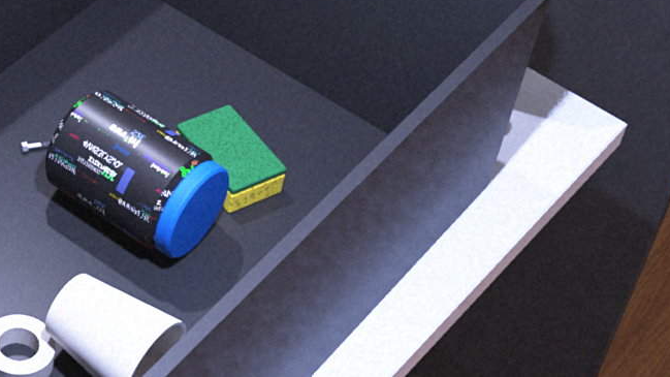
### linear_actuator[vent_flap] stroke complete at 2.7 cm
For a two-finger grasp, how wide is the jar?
Around 9 cm across.

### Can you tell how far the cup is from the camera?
Close to 138 cm.

